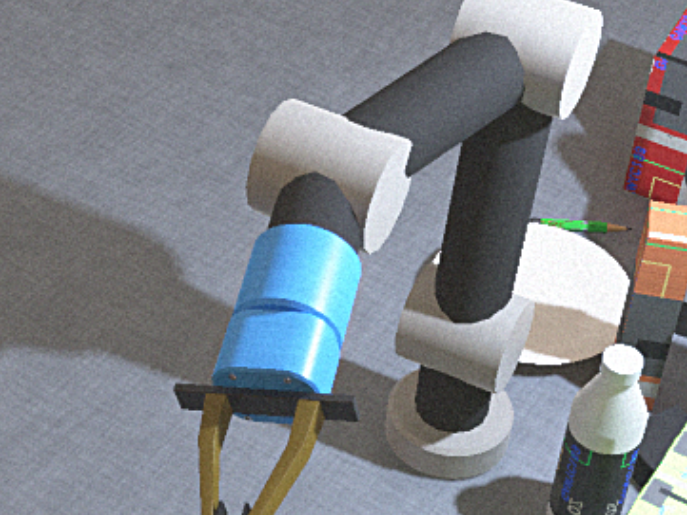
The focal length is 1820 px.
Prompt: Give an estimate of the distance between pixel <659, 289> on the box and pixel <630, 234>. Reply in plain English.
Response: The straight-line distance between pixel <659, 289> on the box and pixel <630, 234> is 0.27 meters.

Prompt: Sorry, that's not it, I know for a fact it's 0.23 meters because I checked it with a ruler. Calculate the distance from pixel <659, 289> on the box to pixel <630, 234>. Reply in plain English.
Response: The vector from pixel <659, 289> on the box to pixel <630, 234> has a length of 0.23 meters.

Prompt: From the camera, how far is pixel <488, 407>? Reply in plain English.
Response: Relative to the camera, pixel <488, 407> sits at a depth of 1.26 meters.

